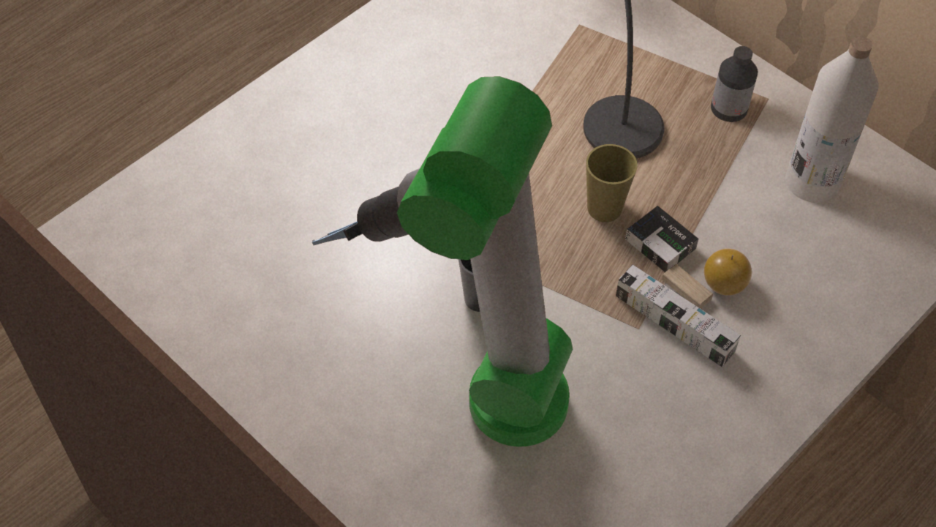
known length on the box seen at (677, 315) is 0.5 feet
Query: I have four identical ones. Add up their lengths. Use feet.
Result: 2
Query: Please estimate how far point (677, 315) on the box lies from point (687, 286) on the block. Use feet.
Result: 0.2
